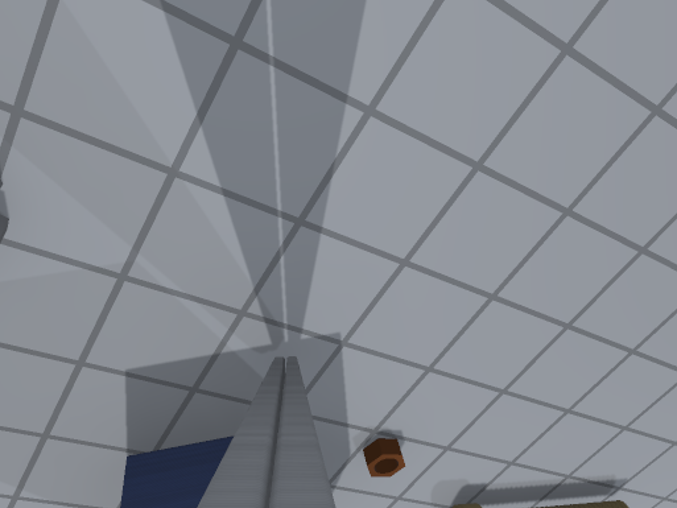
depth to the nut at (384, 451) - 8 inches
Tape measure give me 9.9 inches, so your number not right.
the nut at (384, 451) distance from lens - 9.9 inches
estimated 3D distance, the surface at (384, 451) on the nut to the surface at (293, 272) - 4.1 inches
